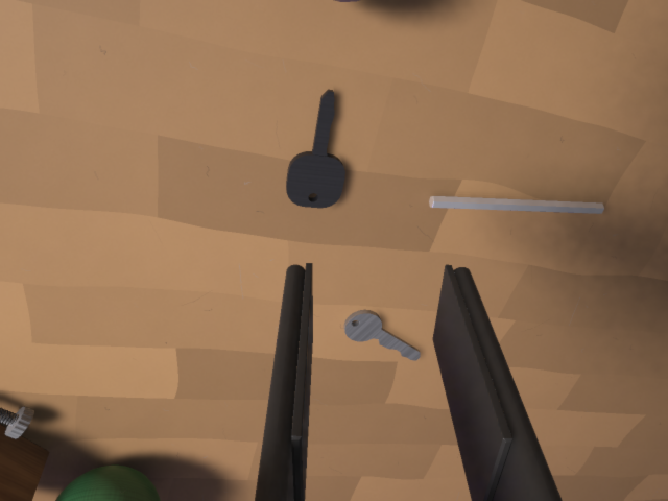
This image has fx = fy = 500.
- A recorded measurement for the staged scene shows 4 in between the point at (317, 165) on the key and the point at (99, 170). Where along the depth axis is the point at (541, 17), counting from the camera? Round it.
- That's 9 in.
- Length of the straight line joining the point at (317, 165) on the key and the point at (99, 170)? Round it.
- I get 4 in.
